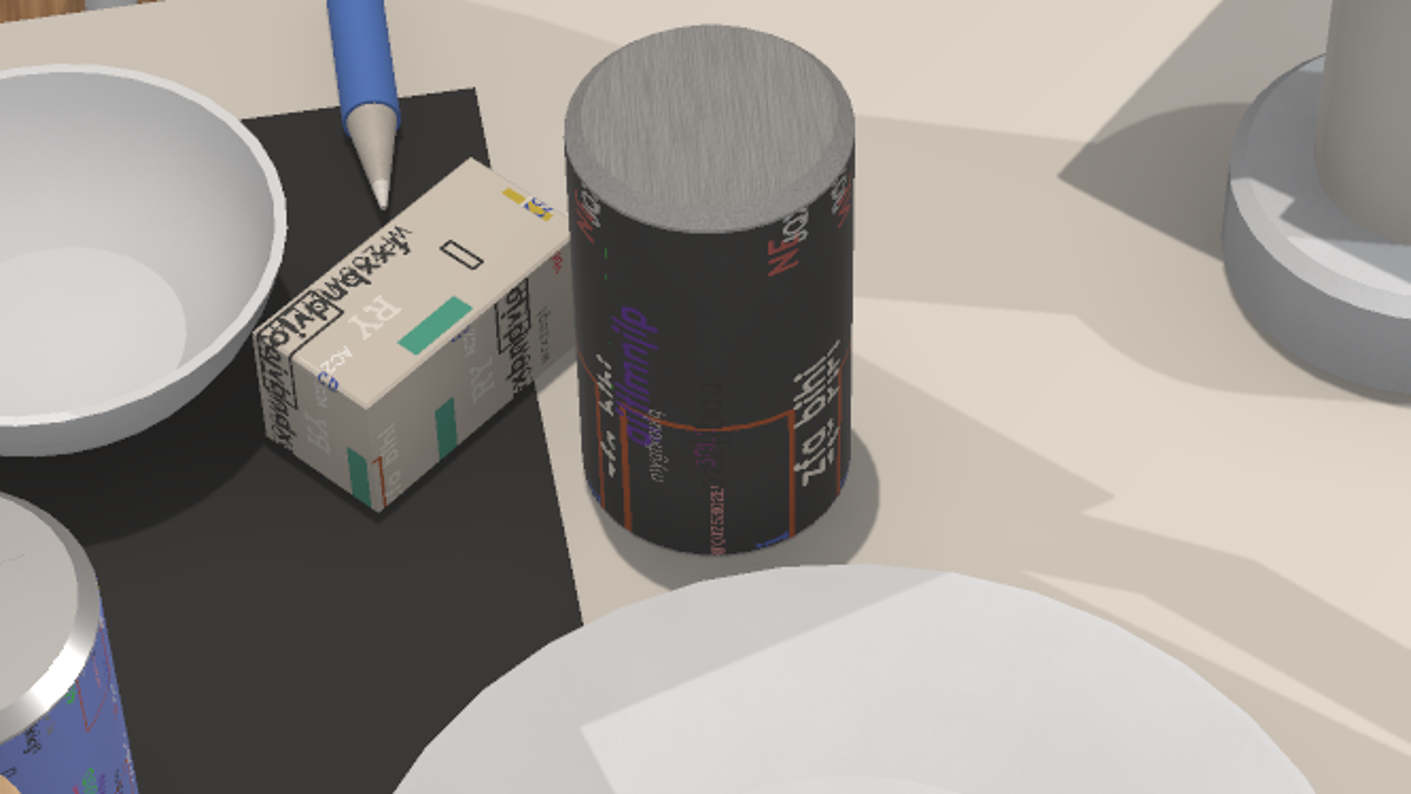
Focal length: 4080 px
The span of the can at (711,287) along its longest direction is 13.2 cm.
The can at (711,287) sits 91.5 cm from the camera.
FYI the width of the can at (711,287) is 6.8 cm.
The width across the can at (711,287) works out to 6.8 cm.
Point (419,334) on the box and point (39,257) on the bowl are 13.3 cm apart.
